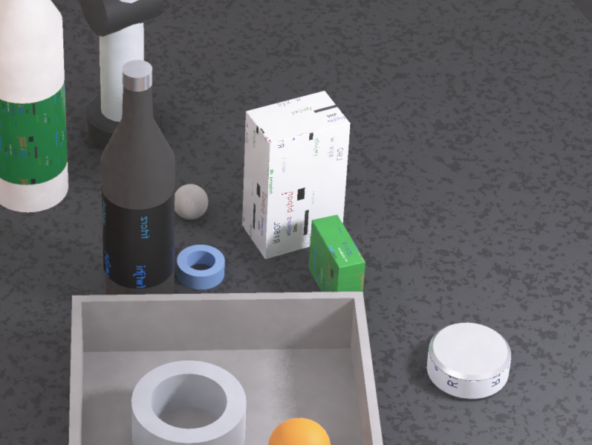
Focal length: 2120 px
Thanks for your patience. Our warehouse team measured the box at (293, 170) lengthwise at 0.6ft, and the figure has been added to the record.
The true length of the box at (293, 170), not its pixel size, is 0.6ft.
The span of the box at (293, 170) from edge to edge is 0.4ft.
